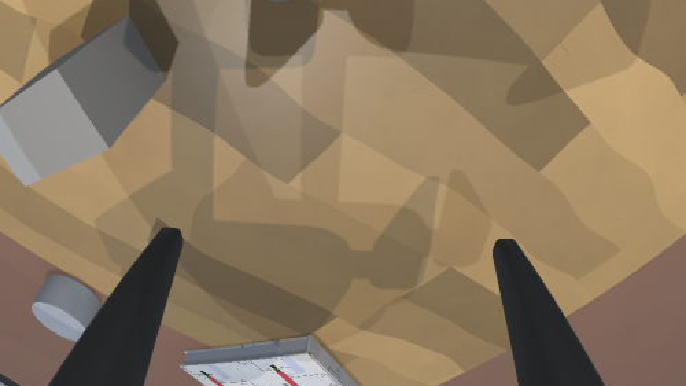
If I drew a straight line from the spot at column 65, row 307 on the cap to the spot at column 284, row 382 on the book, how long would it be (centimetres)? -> 17.4 cm
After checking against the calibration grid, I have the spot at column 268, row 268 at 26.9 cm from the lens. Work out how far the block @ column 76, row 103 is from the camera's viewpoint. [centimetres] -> 13.1 cm
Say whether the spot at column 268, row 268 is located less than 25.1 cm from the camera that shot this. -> No
